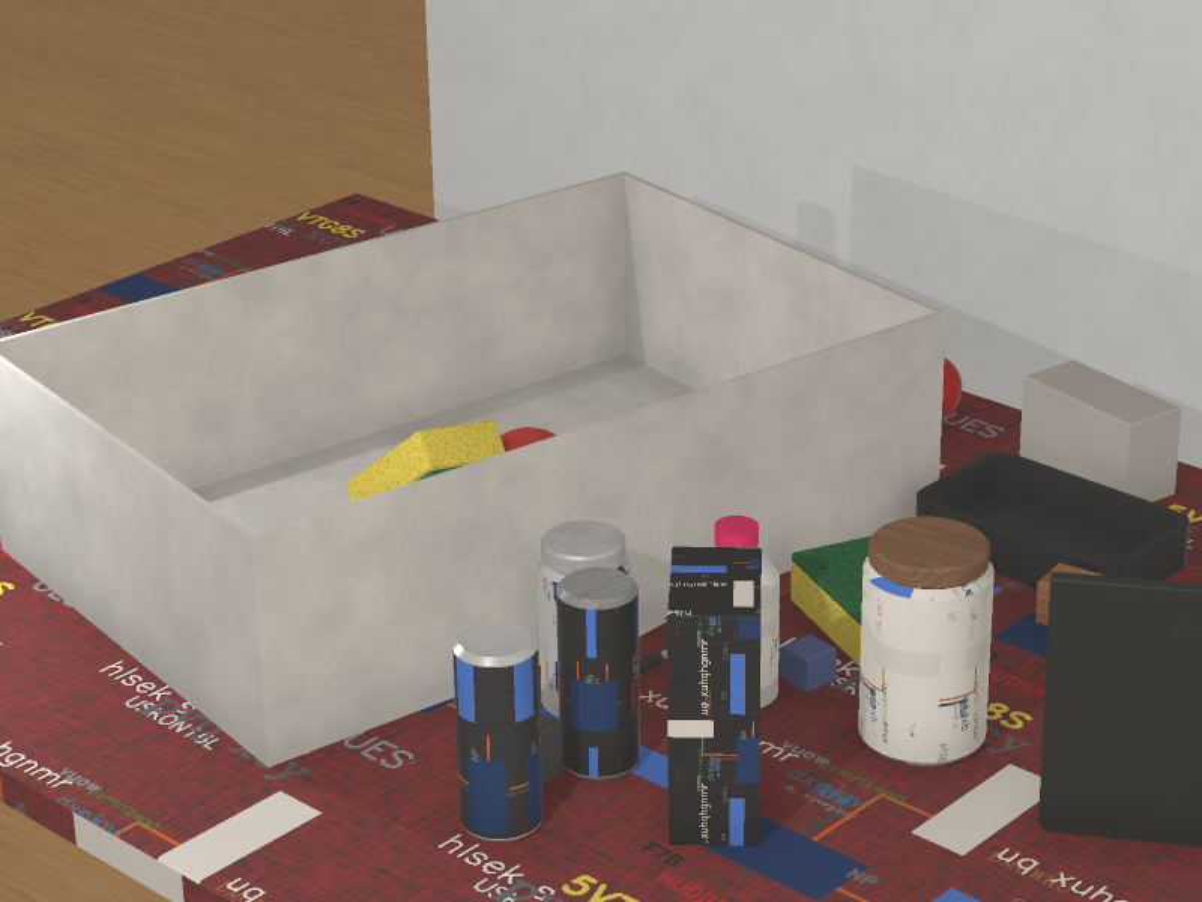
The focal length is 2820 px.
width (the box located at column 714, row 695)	0.2 ft
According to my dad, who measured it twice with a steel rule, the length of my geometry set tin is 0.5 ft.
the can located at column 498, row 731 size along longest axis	0.5 ft
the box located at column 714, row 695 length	0.6 ft
